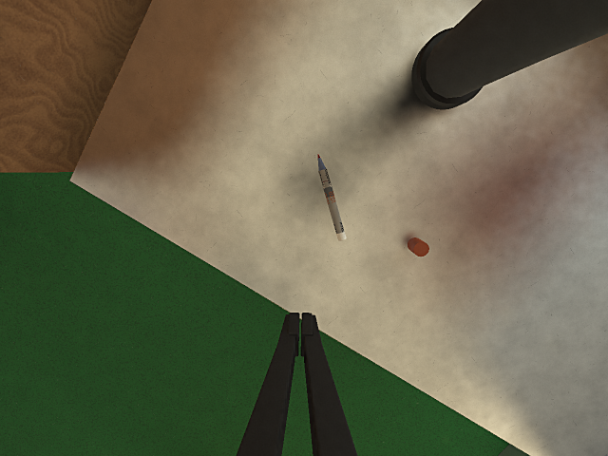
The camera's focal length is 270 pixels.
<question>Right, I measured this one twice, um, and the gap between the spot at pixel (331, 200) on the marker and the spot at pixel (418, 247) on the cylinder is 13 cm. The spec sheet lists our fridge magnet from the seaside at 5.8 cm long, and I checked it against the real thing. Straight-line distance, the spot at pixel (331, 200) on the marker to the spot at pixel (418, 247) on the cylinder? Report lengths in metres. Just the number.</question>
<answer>0.13</answer>
